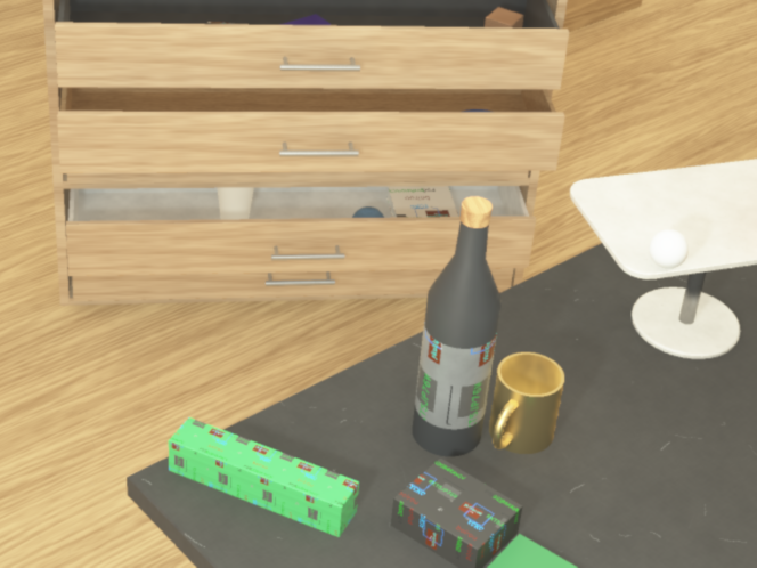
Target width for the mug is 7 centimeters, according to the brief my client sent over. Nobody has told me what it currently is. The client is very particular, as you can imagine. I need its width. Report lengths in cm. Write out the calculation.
Depth ≈ 162.8 cm
Endpoints: (493, 397), (557, 409)
Apparent size = √((557 - 493)² + (409 - 397)²) = 65 px
Focal length ≈ 1530 px
Physical size = depth × apparent size / focal length = 162.8 × 65 / 1530 = 6.9 cm
